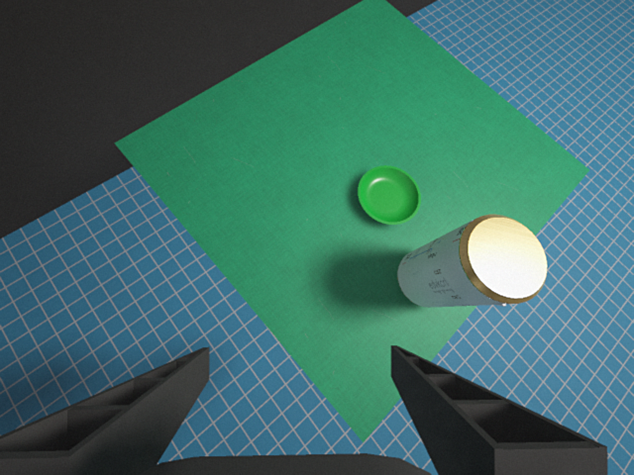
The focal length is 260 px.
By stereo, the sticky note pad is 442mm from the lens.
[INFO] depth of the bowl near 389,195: 322mm.
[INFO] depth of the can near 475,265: 179mm.
